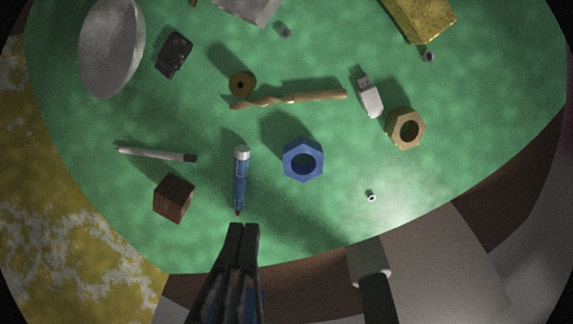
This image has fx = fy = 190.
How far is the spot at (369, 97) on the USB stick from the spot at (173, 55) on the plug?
18.9 centimetres
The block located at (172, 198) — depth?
19.1 centimetres
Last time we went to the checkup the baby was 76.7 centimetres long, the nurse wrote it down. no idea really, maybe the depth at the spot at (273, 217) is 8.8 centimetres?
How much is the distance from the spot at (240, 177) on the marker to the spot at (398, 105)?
18.3 centimetres
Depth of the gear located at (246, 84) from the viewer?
14.2 centimetres
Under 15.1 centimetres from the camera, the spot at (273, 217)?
No
